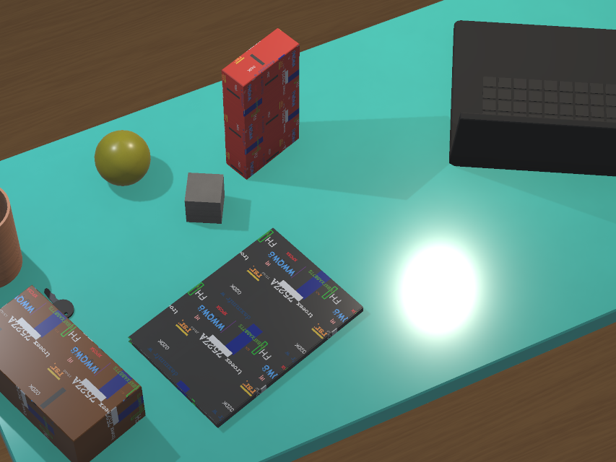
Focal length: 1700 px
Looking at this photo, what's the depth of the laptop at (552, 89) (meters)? Around 2.11 metres
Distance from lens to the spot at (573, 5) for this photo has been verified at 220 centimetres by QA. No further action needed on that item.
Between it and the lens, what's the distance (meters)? 2.2 metres
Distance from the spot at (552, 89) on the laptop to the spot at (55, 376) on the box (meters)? Around 0.72 metres
